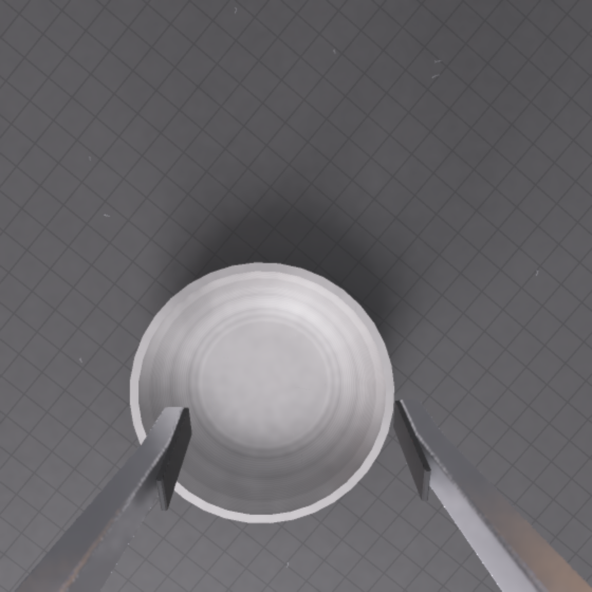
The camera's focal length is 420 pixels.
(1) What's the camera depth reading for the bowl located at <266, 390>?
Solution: The camera is separated from the bowl located at <266, 390> by 16.8 centimeters.
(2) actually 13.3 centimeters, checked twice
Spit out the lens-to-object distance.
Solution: Along the camera's viewing axis, the bowl located at <266, 390> is 13.3 centimeters out.
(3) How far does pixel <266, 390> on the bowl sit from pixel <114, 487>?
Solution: A string stretched from pixel <266, 390> on the bowl to pixel <114, 487> would measure 5.6 centimeters.
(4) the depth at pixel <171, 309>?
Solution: The distance from the camera to pixel <171, 309> is 11.9 centimeters.
